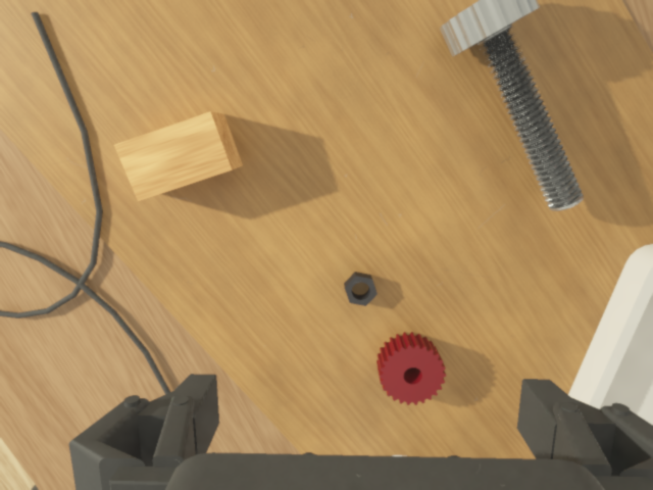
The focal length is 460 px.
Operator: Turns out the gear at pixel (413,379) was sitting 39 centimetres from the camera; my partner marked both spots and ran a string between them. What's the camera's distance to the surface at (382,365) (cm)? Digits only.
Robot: 38.3
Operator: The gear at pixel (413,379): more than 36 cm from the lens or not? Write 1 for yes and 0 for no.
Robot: 1
